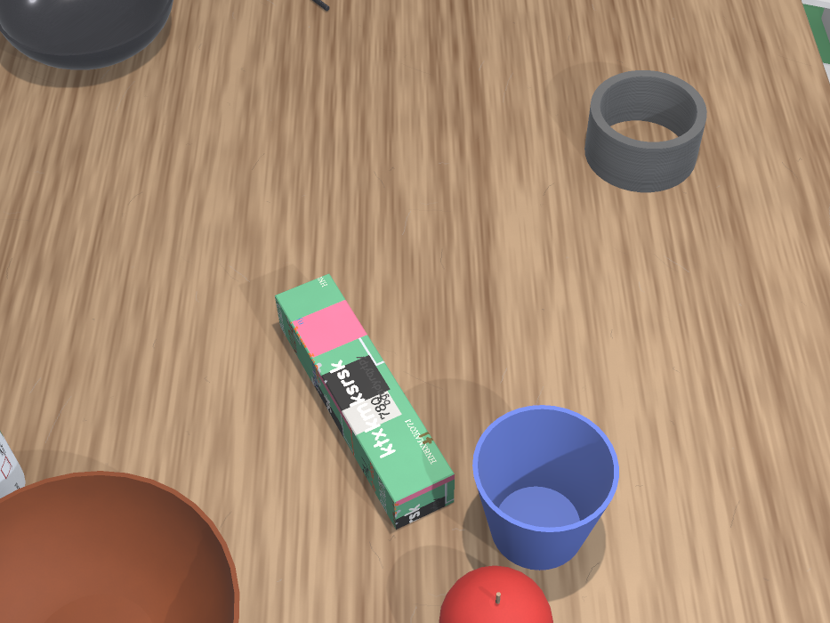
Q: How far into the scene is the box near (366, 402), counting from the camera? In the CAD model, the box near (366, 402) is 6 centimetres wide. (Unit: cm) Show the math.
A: Physical size = 6.0 cm (your figure)
Edge pixels: (332, 417), (395, 381)
Size in pixels = √((395 − 332)² + (417 − 381)²) = 73 px
Focal length ≈ 1160 px
Depth = focal length × physical size / size in pixels = 1160 × 6.0 / 73 = 95.3 cm
